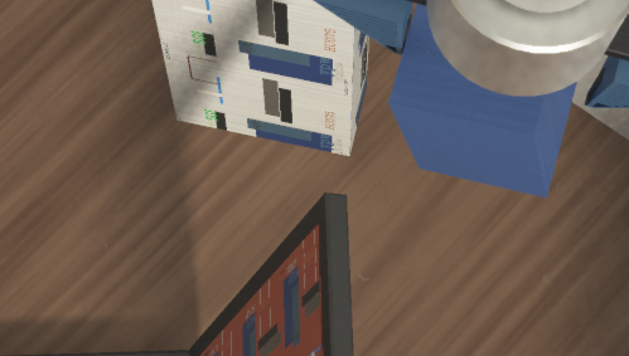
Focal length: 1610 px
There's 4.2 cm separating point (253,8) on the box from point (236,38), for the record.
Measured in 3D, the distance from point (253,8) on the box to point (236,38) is 4.2 cm.
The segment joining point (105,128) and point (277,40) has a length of 18.2 cm.
